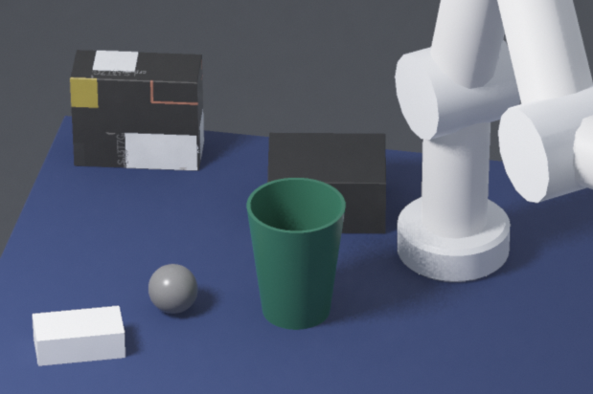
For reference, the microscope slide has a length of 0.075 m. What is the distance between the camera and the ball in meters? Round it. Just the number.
3
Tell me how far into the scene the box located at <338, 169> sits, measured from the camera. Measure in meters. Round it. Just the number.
3.1
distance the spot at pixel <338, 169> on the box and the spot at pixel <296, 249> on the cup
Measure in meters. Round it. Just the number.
0.2
